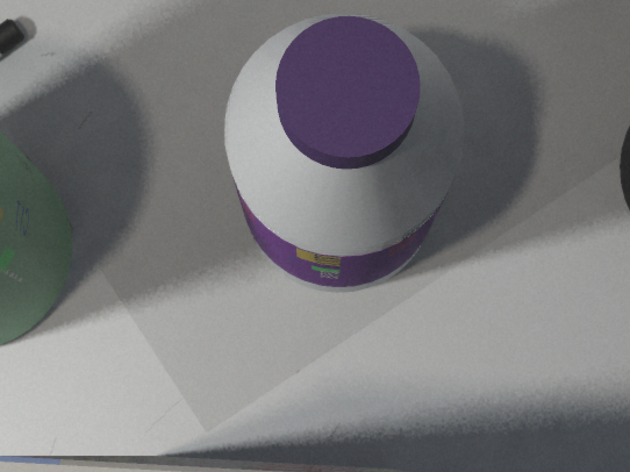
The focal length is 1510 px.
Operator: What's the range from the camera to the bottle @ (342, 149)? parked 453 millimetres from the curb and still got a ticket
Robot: 310 millimetres.
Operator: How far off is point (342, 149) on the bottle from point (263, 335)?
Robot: 142 millimetres.
